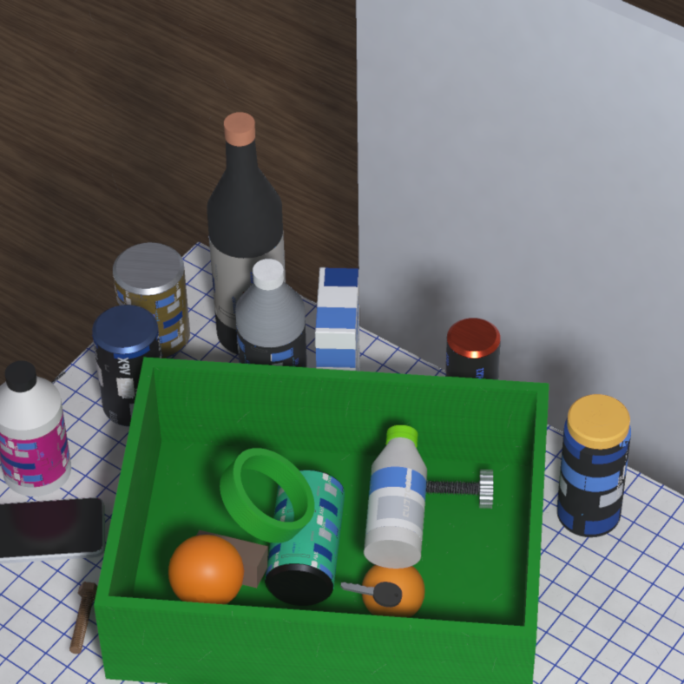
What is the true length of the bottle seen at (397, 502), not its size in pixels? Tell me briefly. Along its longest axis, the bottle seen at (397, 502) measures 0.14 metres.
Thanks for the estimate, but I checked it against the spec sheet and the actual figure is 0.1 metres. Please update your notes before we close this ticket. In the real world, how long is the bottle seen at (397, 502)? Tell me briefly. The true length of the bottle seen at (397, 502), not its pixel size, is 0.1 metres.
